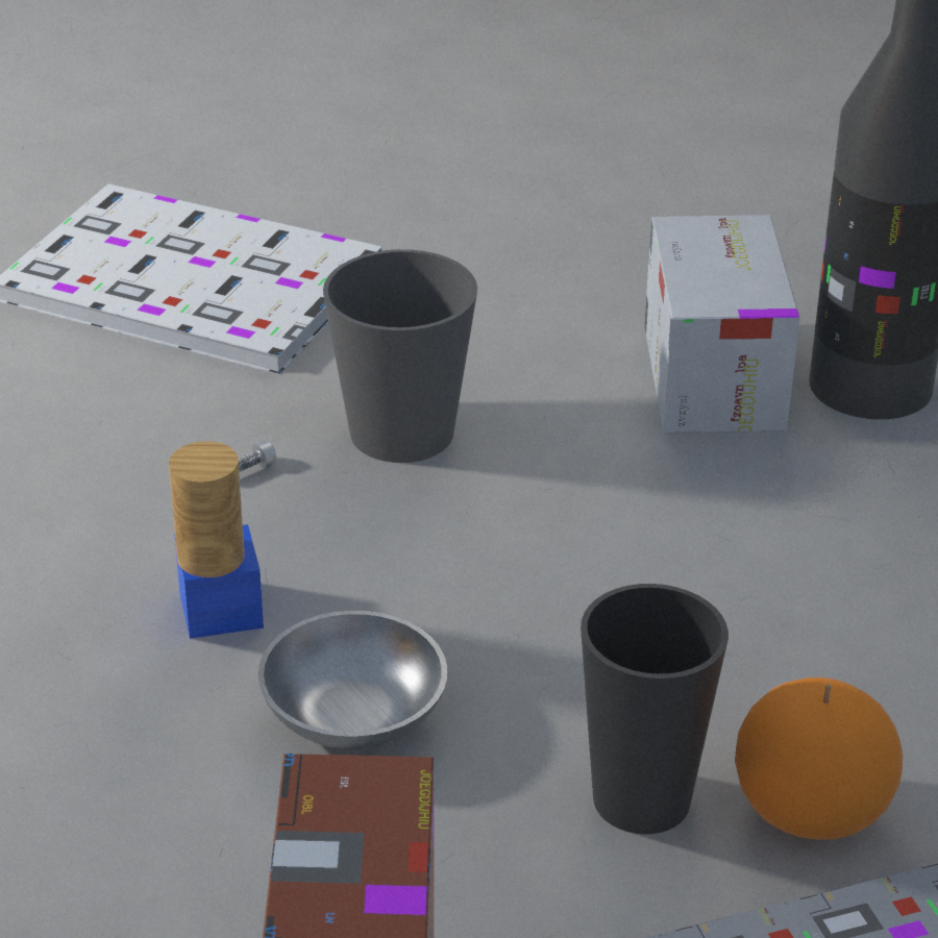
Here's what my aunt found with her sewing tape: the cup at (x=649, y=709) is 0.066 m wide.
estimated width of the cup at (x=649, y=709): 0.066 m
